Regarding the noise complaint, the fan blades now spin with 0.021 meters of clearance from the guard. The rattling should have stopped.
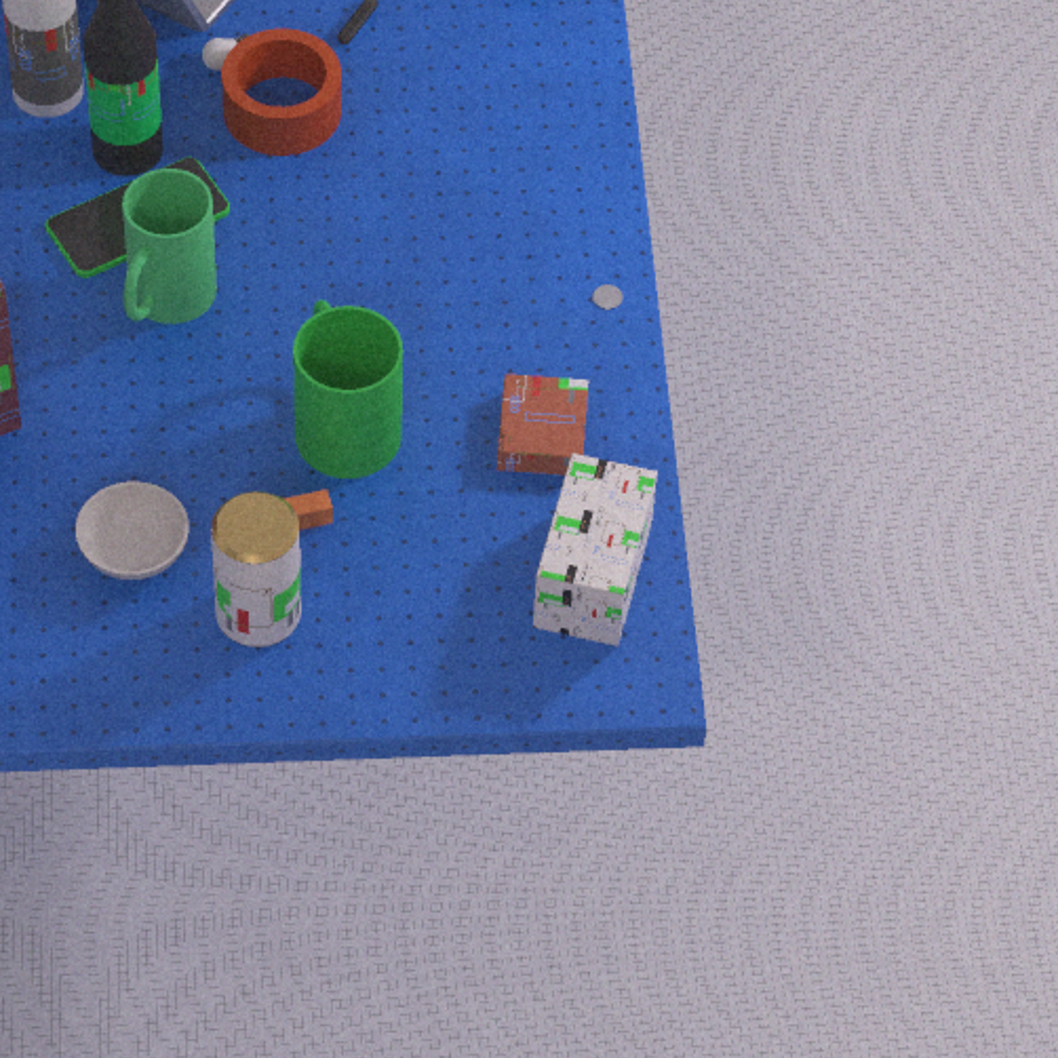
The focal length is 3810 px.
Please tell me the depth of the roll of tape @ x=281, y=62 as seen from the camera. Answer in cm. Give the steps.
Actual size ≈ 9.9 cm
Edge pixels: (222, 92), (340, 92)
Apparent size = 340 − 222 = 118 px
Depth = focal length × actual size / apparent size = 3810 × 9.9 / 118 = 319.7 cm
